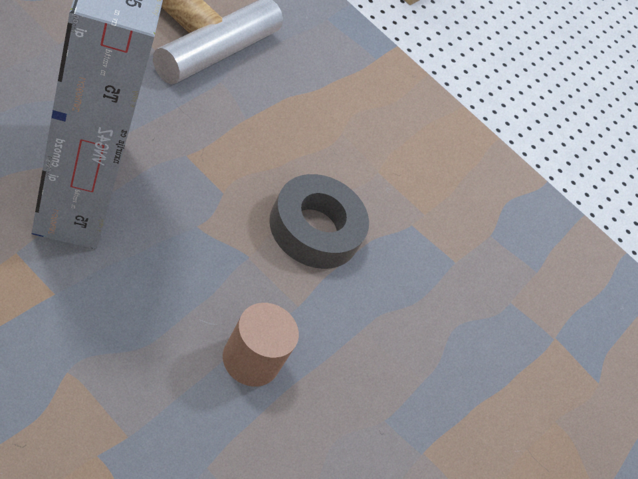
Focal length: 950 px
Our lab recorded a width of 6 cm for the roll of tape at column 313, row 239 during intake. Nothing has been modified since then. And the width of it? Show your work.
Real size = 6.0 cm (as stated)
No estimate is needed, so the answer is 6.0 cm.
